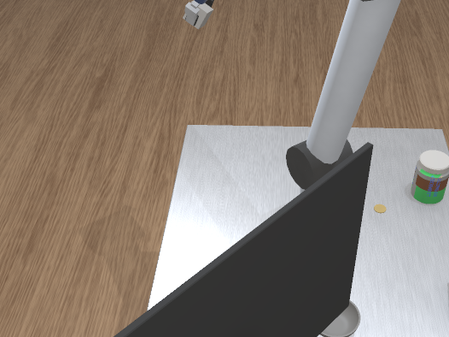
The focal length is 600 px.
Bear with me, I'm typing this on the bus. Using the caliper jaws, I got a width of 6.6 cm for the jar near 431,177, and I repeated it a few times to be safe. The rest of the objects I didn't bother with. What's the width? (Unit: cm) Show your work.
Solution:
True size = 6.6 cm, as given
So the width is 6.6 cm.
